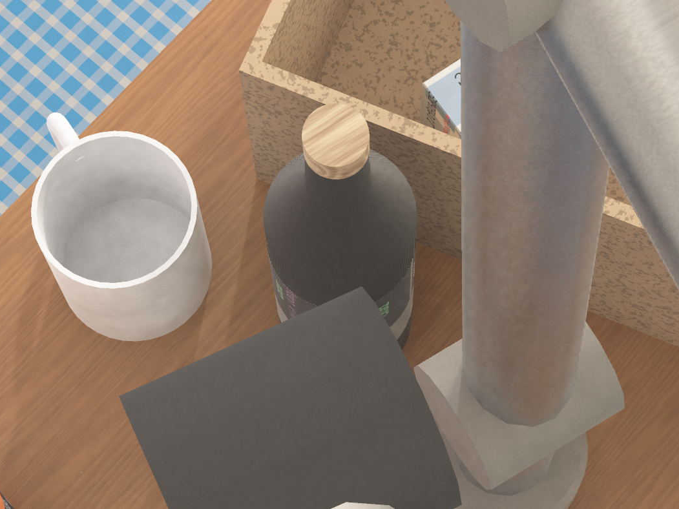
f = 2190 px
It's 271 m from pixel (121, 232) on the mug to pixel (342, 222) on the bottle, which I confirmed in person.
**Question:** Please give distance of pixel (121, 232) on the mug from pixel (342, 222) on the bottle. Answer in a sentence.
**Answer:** I think there's been a mix-up: it looks like 271mm, not 271 m.

